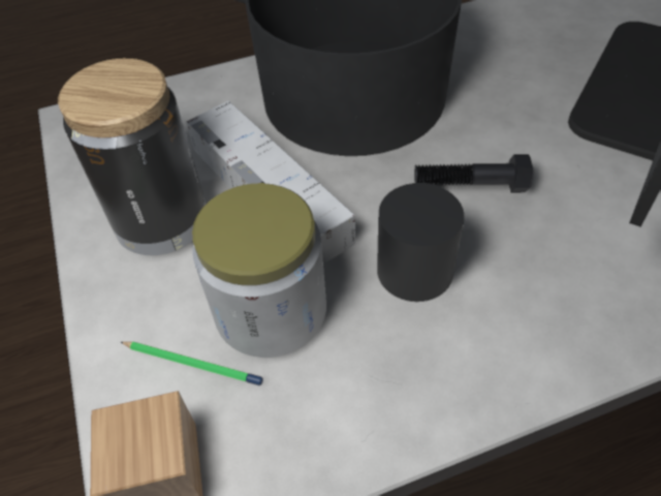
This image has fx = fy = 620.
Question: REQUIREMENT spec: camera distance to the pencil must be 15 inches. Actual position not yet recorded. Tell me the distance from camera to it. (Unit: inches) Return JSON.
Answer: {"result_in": 18.2}

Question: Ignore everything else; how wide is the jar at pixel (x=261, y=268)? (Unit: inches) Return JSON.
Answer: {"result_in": 3.3}

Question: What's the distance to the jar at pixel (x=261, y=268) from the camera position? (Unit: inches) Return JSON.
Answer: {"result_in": 15.4}

